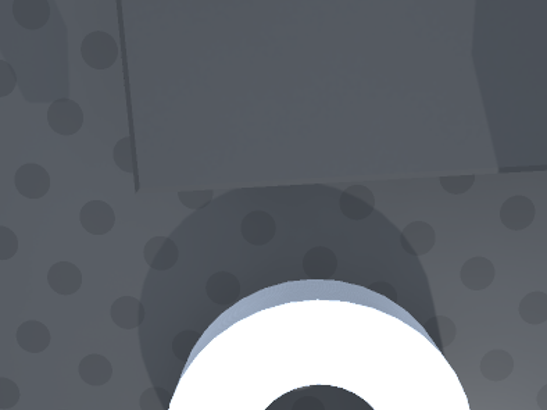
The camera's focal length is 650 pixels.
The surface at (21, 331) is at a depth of 163 millimeters.
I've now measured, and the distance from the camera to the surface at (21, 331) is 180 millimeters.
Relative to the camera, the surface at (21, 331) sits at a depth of 180 millimeters.
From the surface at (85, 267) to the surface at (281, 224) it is 55 millimeters.
